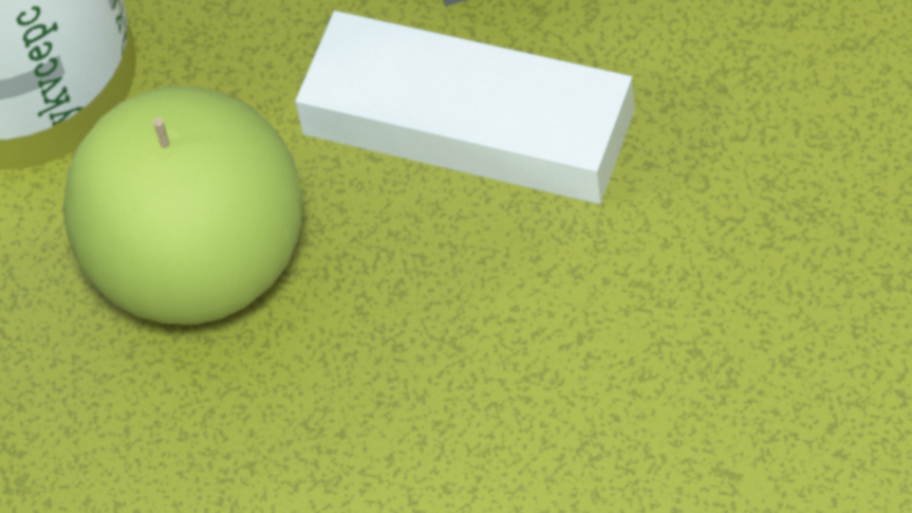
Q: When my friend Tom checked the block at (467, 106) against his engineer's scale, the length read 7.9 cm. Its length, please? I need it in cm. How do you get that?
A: Actual size: about 7.9 cm (from the question)
Answer: 7.9 cm
